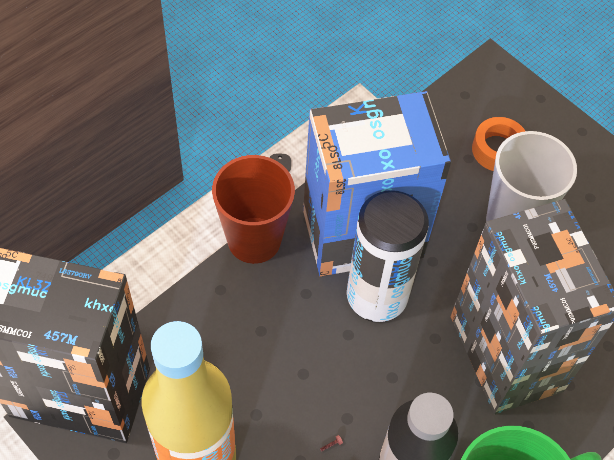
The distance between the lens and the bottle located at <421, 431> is 69.7 centimetres.
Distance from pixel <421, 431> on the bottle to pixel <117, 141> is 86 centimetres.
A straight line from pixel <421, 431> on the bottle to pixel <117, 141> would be 86 centimetres long.
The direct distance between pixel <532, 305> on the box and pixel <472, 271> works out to 9.5 centimetres.
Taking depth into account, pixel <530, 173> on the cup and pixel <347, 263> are 17.9 centimetres apart.
